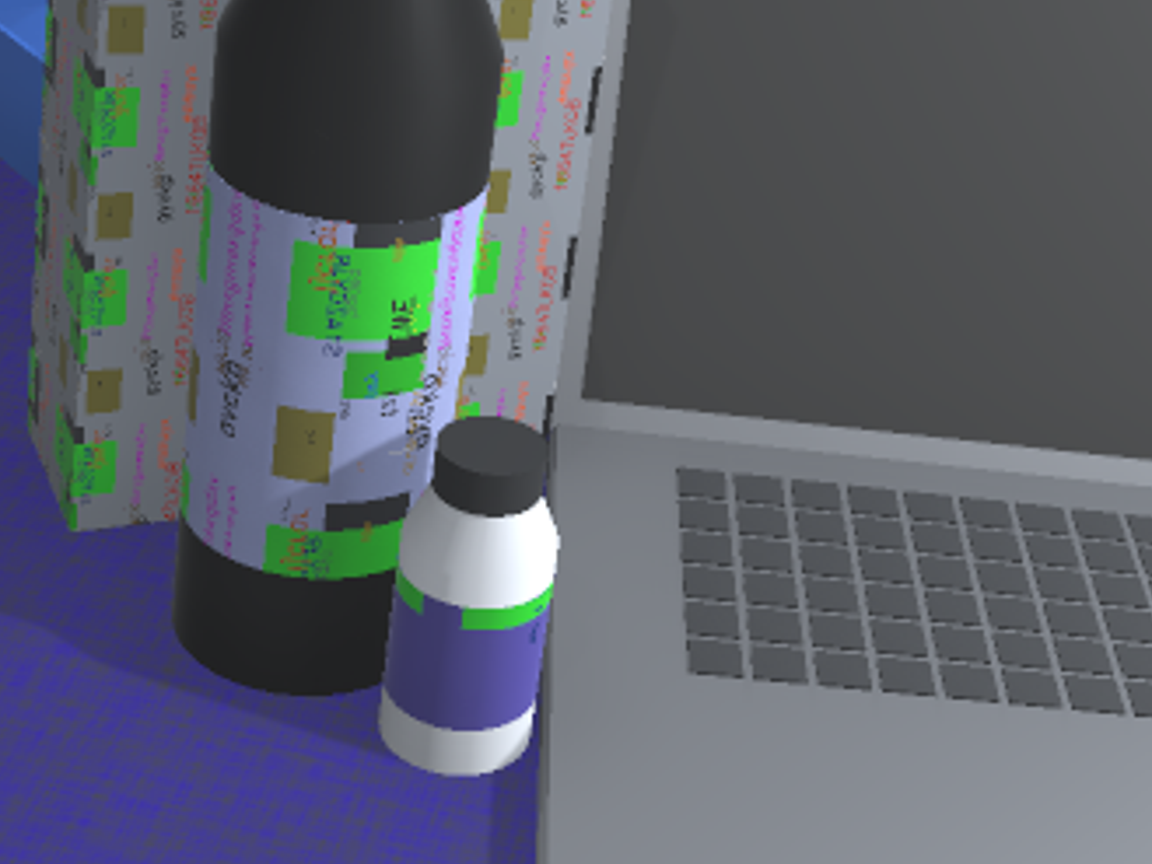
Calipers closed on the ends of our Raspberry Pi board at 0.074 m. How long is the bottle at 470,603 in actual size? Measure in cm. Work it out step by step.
Distance from the camera ≈ 69.2 cm
Opposite edges: (450, 770), (494, 416)
Size in the image = √((494 - 450)² + (770 - 416)²) = 357 px
Focal length ≈ 2560 px
True size = distance from the camera · size in the image / focal length = 69.2 · 357 / 2560 = 9.7 cm
